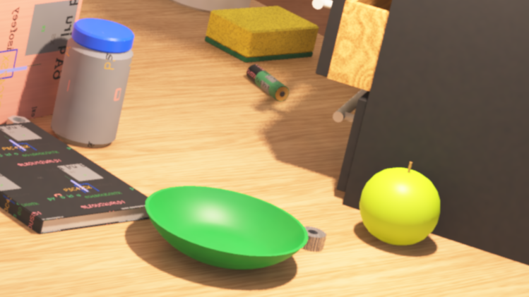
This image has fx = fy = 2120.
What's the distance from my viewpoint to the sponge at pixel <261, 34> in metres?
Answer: Roughly 2.4 meters
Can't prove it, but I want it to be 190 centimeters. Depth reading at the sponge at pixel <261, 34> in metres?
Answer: Roughly 2.4 meters
